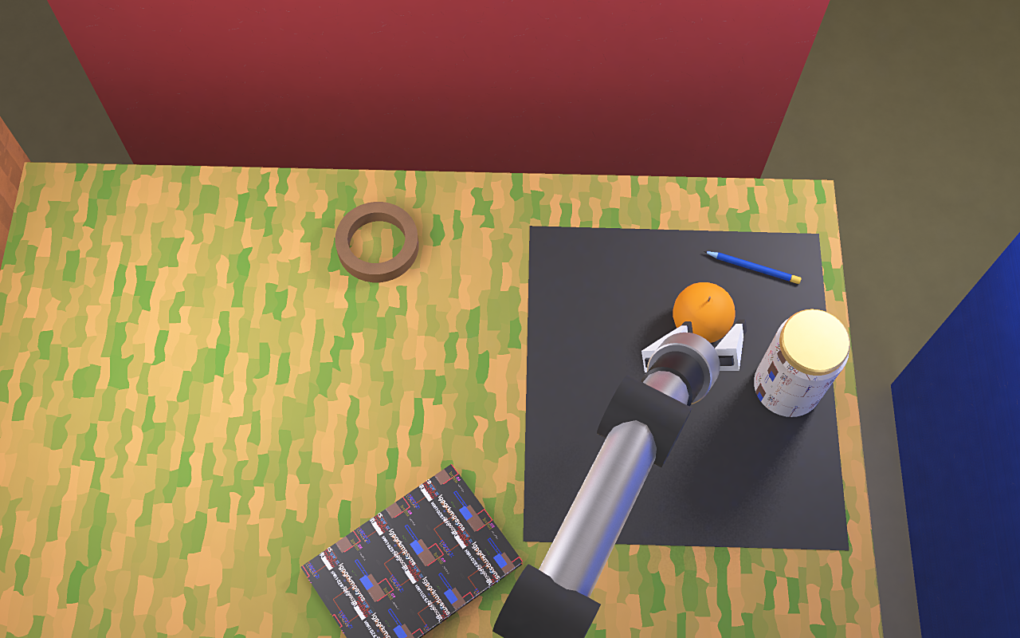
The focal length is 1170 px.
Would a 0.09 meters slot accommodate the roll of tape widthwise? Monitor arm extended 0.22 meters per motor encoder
No.
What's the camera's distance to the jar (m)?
Roughly 1.34 meters.
